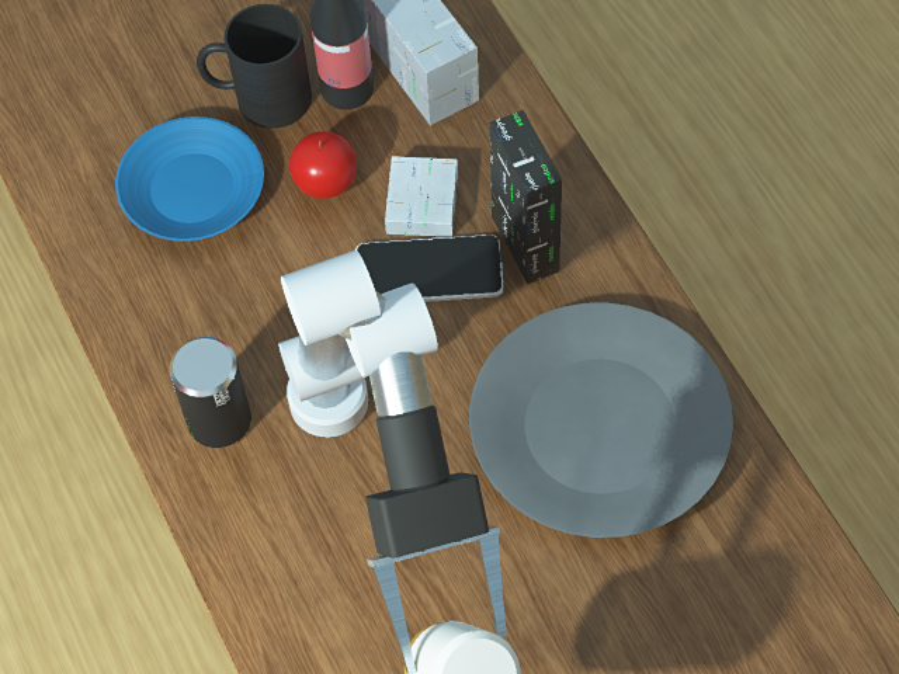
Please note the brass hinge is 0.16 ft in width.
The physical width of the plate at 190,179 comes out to 0.5 ft.
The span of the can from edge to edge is 0.2 ft.
